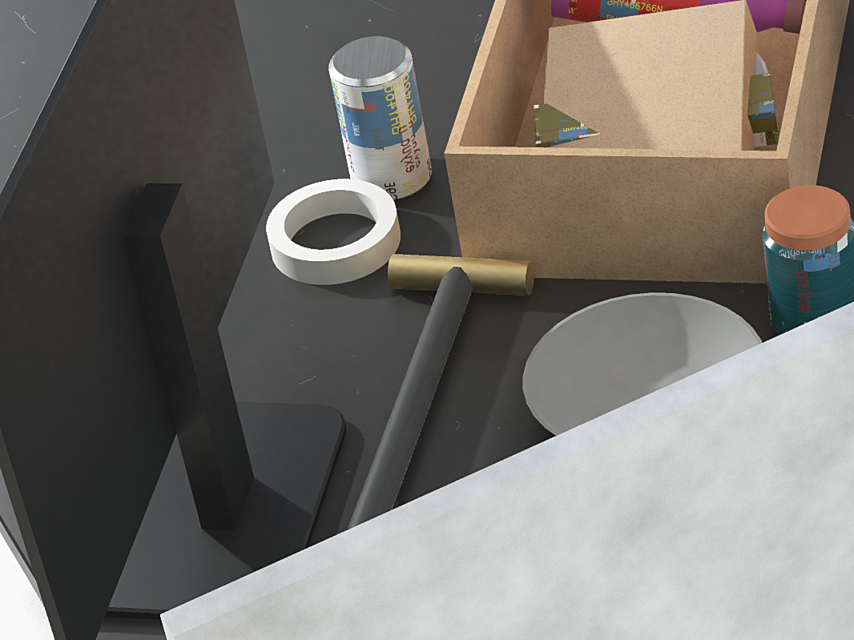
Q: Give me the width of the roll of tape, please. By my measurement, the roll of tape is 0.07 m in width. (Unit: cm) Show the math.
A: Physical size ≈ 7.0 cm (your figure)
Answer: 7.0 cm
